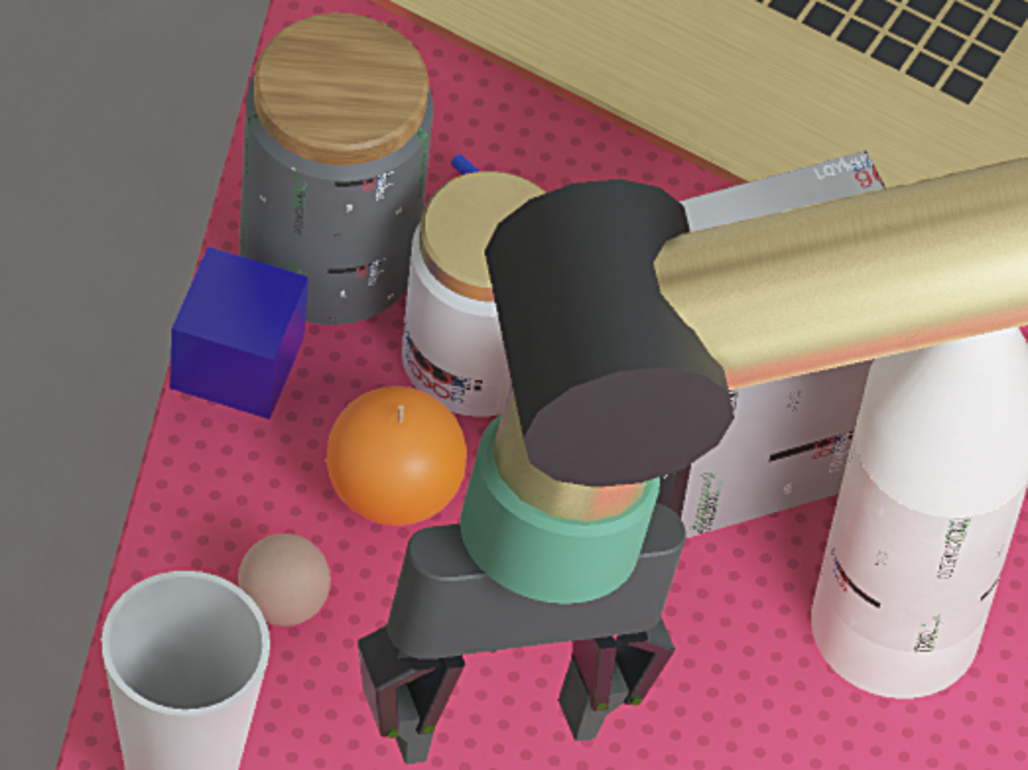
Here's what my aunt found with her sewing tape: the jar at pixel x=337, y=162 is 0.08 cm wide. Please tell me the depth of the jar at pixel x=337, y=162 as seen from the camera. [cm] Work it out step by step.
0.08 cm can't be right, so I'll go by the picture.
True size ≈ 8.3 cm
Endpoints: (242, 164), (425, 173)
Size in pixels = √((425 − 242)² + (173 − 164)²) = 183 px
Focal length ≈ 4650 px
Distance = focal length × true size / size in pixels = 4650 × 8.3 / 183 = 210.9 cm
